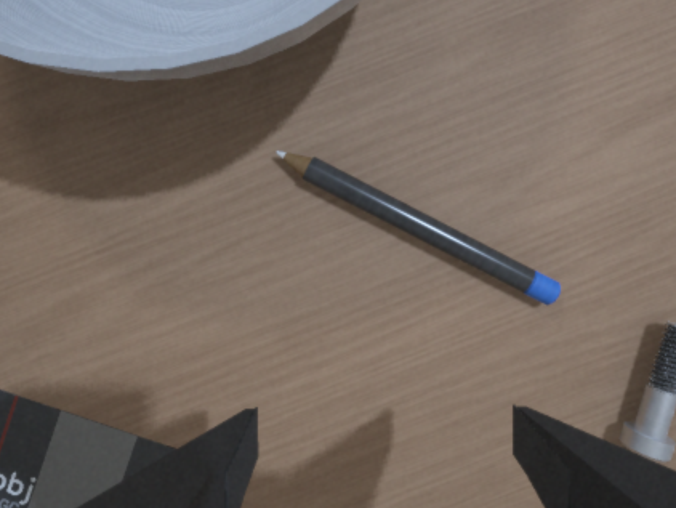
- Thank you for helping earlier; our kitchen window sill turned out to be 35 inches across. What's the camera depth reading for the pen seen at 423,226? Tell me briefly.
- Approximately 7.6 inches.
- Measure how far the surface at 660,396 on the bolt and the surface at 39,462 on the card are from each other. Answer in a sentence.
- The distance is about 9.8 inches.
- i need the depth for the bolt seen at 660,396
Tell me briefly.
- Around 7.7 inches.
